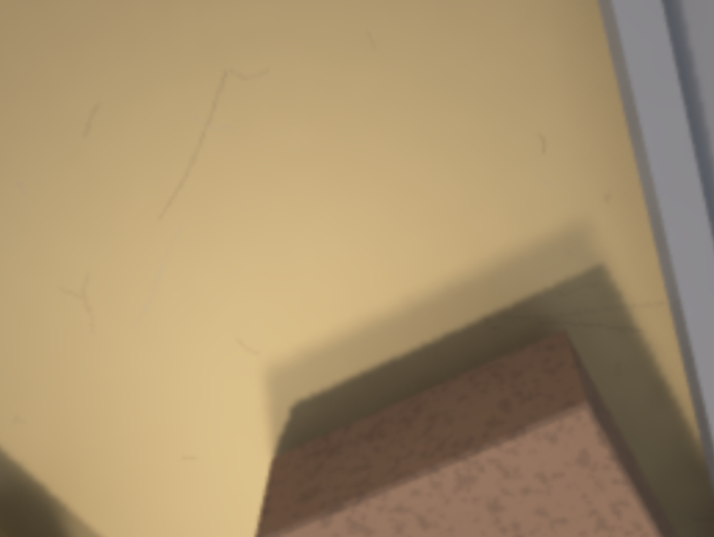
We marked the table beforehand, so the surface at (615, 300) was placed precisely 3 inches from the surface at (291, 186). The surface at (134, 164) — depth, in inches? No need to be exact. Approximately 9 inches.
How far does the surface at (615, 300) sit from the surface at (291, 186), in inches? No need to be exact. 3 inches.
